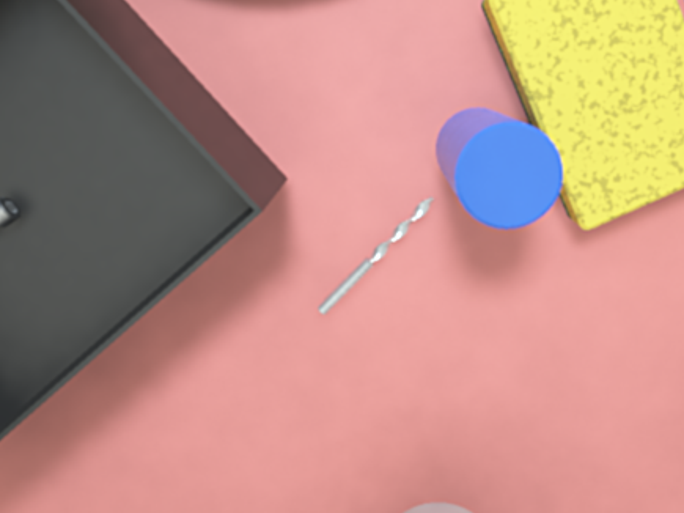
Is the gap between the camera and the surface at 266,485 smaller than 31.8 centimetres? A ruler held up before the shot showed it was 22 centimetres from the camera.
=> Yes.
